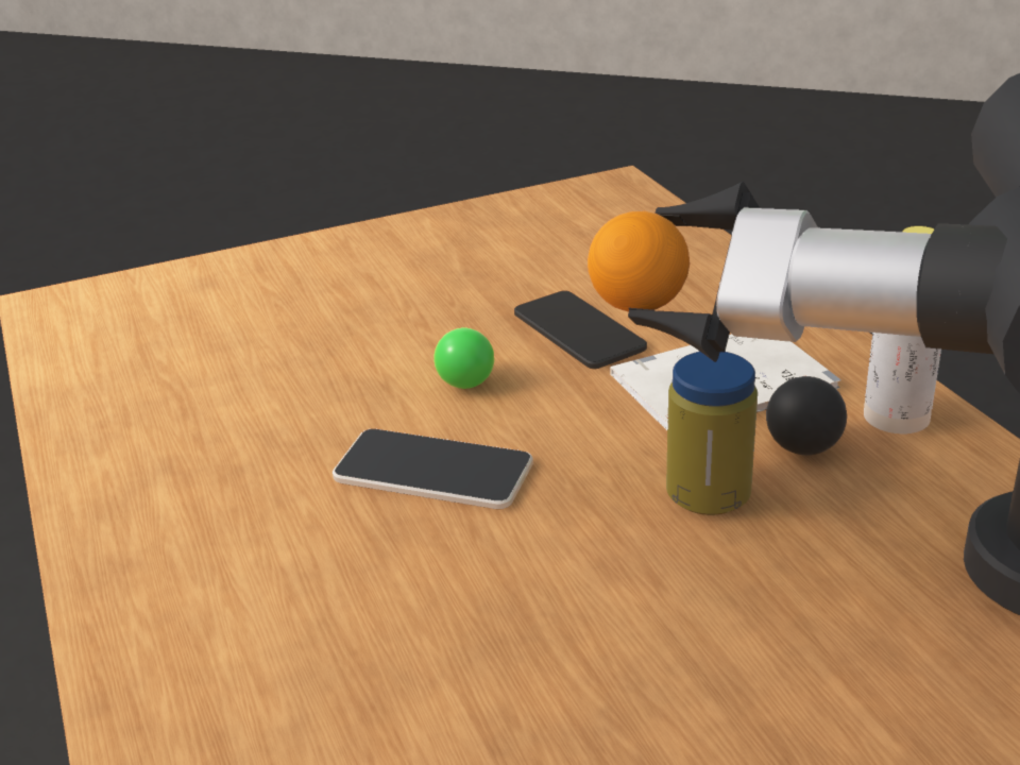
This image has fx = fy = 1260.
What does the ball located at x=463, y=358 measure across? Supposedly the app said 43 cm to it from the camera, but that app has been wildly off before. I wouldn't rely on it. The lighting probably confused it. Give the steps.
Distance ~ 116.5 cm
Edge pixels: (434, 358), (493, 358)
Apparent span = 493 - 434 = 59 px
Actual span = distance * apparent span / focal length = 116.5 * 59 / 1260 = 5.5 cm
